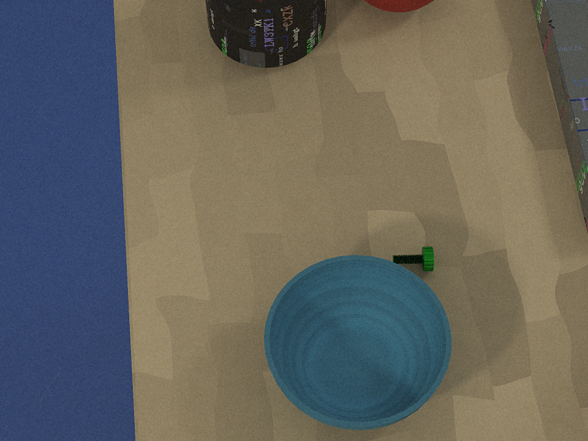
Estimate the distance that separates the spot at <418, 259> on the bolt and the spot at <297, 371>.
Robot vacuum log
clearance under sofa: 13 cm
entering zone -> I'd say 9.9 cm.
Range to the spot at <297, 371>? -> It's 71.2 cm away.
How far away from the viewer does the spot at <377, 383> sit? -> Around 71.5 cm.
